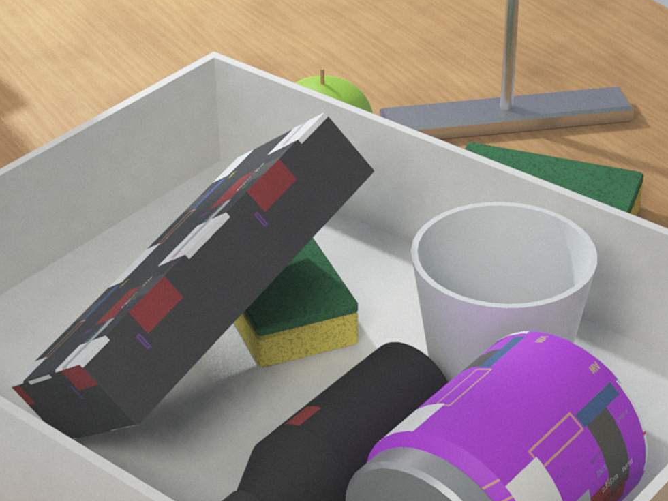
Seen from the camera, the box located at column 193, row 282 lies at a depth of 28.8 inches.
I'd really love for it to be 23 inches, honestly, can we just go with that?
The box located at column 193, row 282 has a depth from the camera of 28.8 inches.
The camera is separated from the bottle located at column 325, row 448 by 28 inches.
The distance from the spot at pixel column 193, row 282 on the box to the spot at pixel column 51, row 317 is 6.6 inches.
